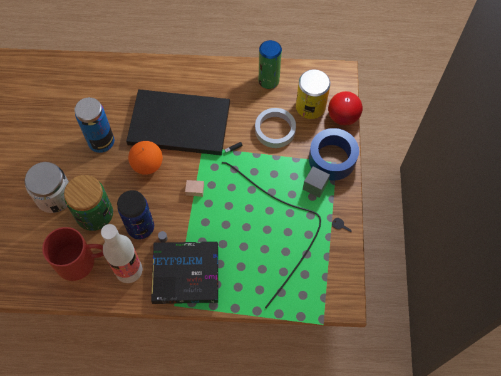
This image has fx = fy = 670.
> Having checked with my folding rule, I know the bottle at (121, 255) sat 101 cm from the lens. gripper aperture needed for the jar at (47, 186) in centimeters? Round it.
7 cm.
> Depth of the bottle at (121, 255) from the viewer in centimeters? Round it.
101 cm.
